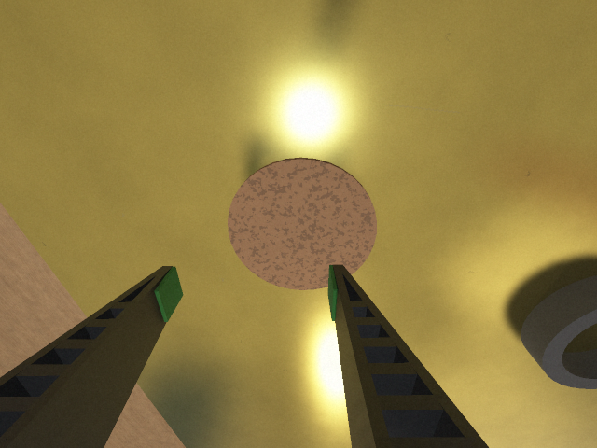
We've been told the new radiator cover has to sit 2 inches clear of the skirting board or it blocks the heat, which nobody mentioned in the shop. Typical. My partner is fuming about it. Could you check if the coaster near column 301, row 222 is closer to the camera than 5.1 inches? nope
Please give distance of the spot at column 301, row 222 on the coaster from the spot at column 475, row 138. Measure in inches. approximately 4.6 inches
